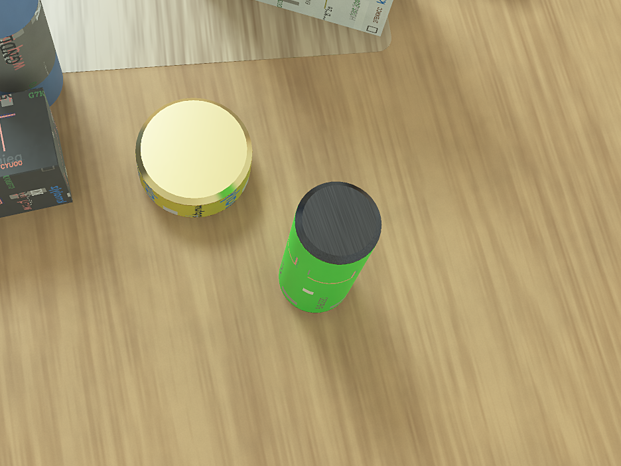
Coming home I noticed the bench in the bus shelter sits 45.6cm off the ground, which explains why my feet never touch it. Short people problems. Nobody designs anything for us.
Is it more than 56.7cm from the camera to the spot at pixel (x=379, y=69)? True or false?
True
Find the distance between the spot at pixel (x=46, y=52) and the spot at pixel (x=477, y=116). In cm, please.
33.4cm
